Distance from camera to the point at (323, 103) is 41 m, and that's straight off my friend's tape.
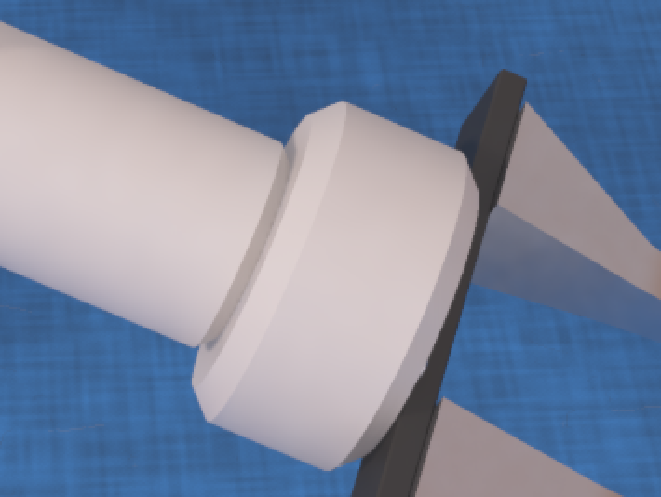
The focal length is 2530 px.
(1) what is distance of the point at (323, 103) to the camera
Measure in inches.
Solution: It looks closer to 40.8 in, so I'd double-check that 41 m.
